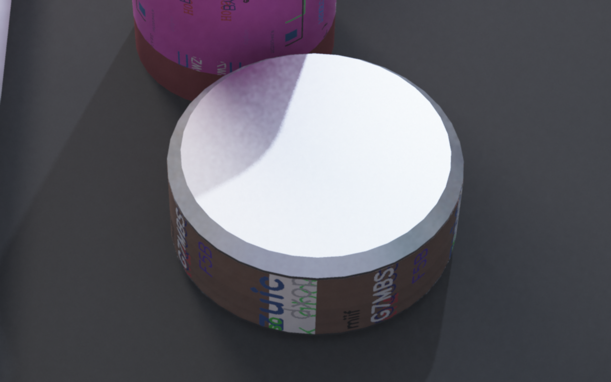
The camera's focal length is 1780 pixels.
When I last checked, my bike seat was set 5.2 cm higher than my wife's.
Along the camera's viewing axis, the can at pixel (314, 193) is 49.7 cm out.
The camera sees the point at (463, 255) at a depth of 52.9 cm.
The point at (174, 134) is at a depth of 51.5 cm.
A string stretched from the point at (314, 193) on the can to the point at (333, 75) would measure 4.6 cm.
